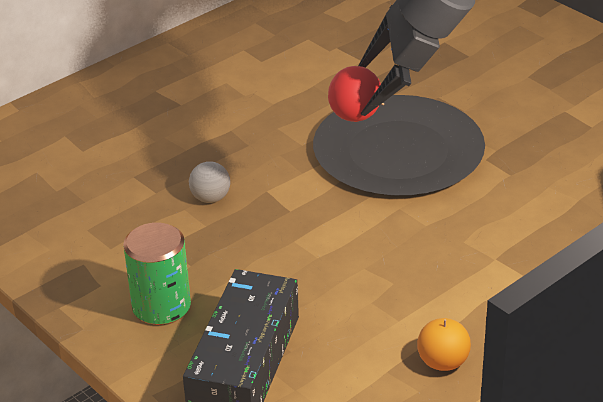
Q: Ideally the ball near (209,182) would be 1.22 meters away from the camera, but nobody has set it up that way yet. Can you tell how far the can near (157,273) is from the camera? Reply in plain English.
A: The can near (157,273) has a depth from the camera of 1.7 meters.
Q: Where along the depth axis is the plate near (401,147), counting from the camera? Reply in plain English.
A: The camera is separated from the plate near (401,147) by 2.03 meters.
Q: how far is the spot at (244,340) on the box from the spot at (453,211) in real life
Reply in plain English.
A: In the real scene, the spot at (244,340) on the box and the spot at (453,211) are separated by 0.42 meters, point to point.
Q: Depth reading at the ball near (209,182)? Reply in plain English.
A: The distance between the lens and the ball near (209,182) is 1.9 meters.
